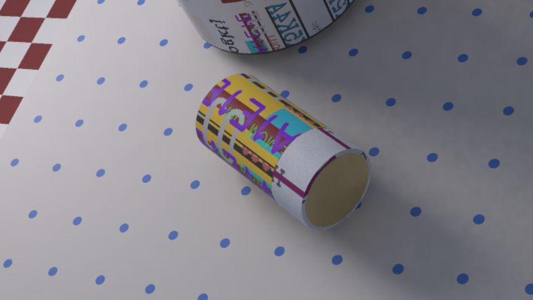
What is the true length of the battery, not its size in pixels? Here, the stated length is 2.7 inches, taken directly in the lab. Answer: 2.7 inches
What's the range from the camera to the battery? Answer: 13.9 inches
